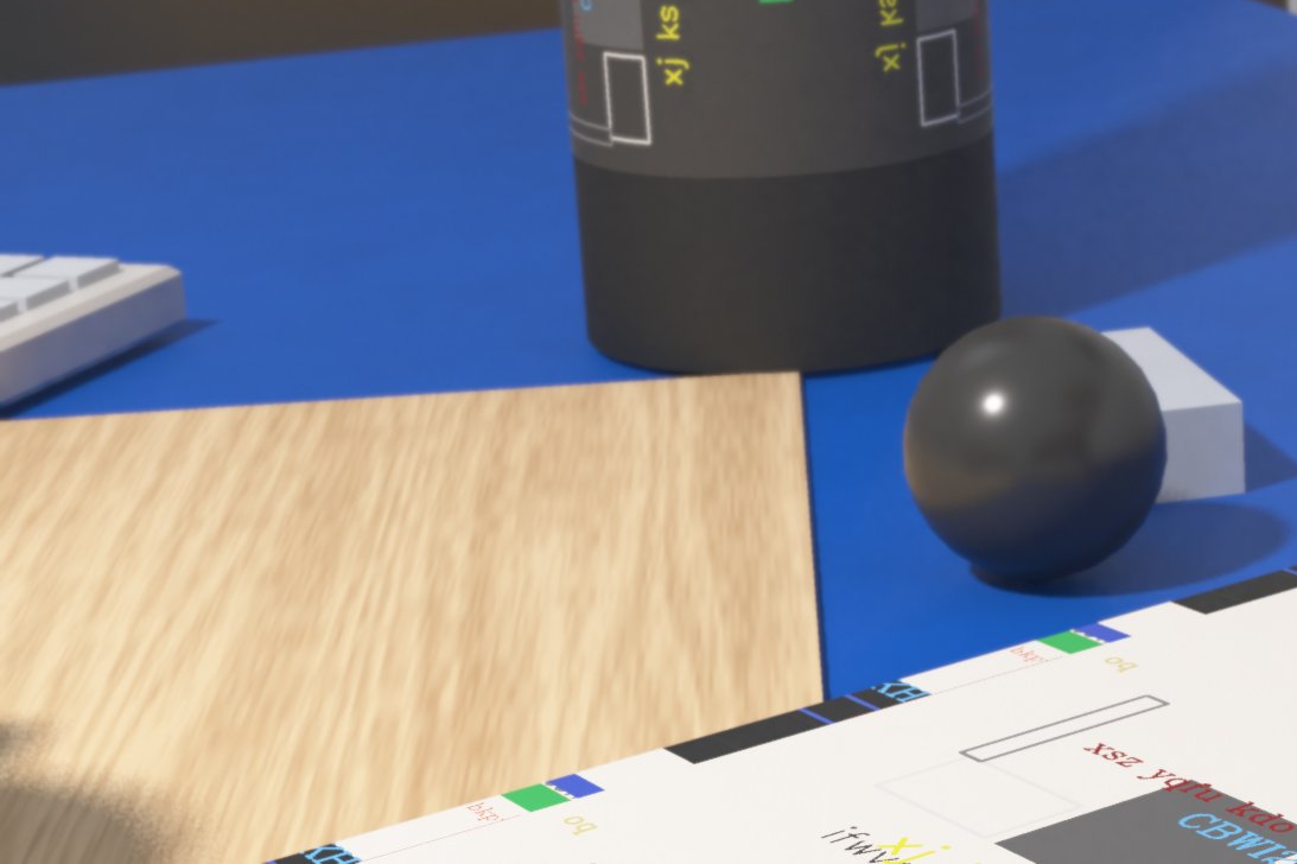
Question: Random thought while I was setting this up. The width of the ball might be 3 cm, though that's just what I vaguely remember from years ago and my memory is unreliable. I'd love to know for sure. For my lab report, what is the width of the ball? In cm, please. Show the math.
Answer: Depth ~ 56.1 cm
Edges: (941, 540), (1128, 354)
Size in pixels = sqrt((1128 - 941)**2 + (540 - 354)**2) = 264 px
Focal length ~ 3520 px
Actual size = depth * size in pixels / focal length = 56.1 * 264 / 3520 = 4.2 cm
